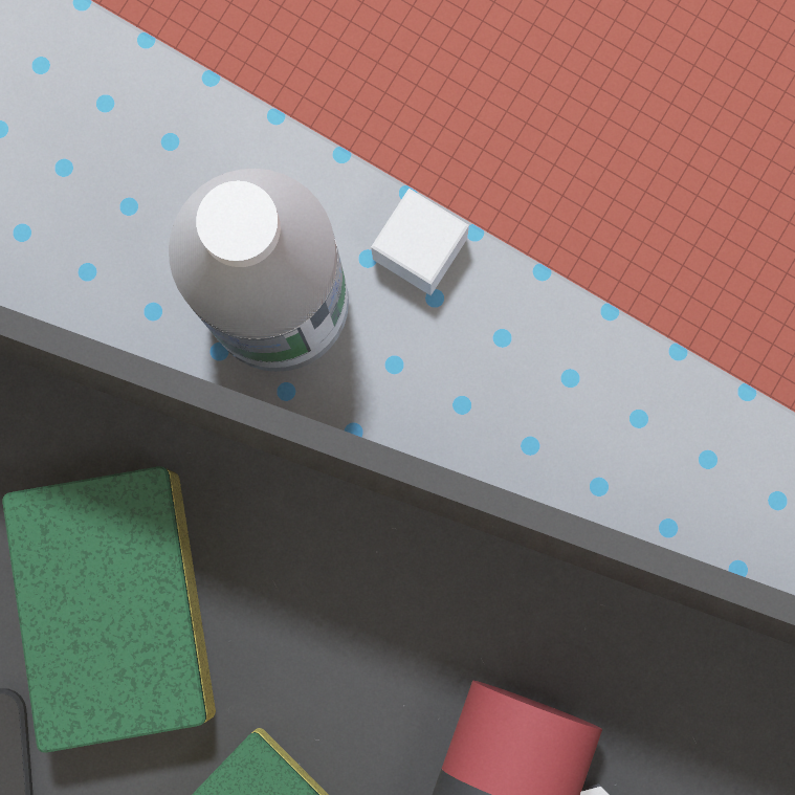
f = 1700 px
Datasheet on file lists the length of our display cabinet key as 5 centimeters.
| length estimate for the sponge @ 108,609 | 11.4 centimeters |
